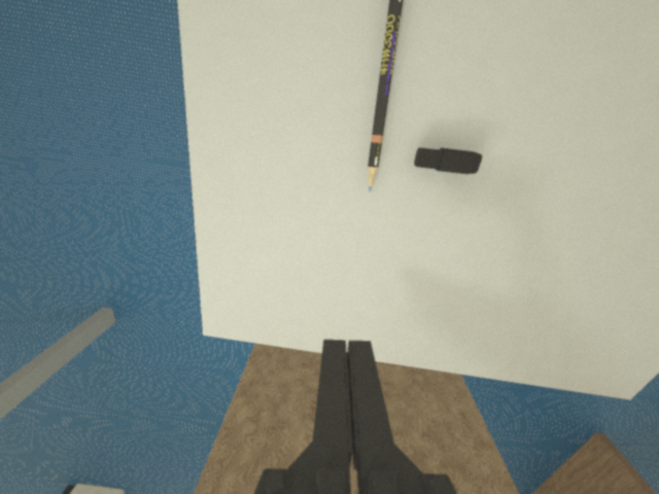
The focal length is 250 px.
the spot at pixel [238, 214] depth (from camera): 22.6 cm.
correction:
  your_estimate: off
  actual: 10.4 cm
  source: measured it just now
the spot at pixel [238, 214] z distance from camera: 10.4 cm.
